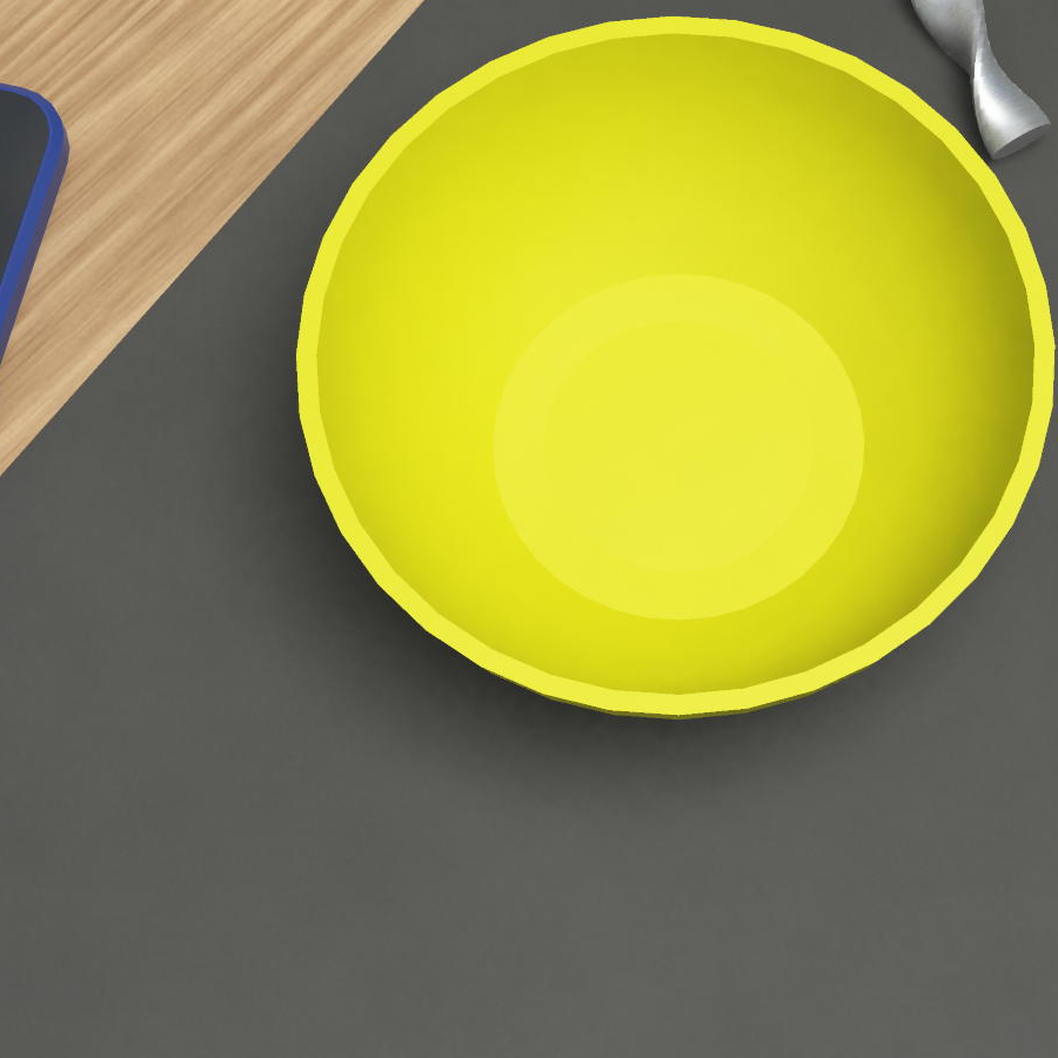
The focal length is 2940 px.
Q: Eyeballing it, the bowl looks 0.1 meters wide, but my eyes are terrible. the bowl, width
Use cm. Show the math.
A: Depth ≈ 43.5 cm
Edge pixels: (417, 623), (931, 108)
Size in pixels = sqrt((931 - 417)^2 + (623 - 108)^2) = 728 px
Real size = depth * size in pixels / focal length = 43.5 * 728 / 2940 = 10.8 cm
